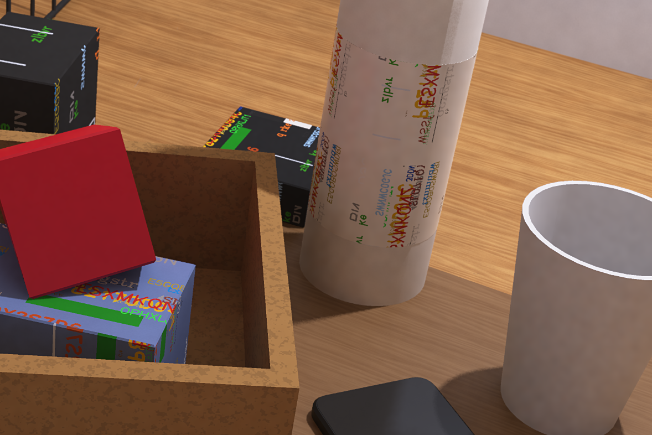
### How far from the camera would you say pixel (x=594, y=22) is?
40.1 in

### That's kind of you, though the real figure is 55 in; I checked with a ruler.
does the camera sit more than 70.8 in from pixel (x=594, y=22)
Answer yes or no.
no

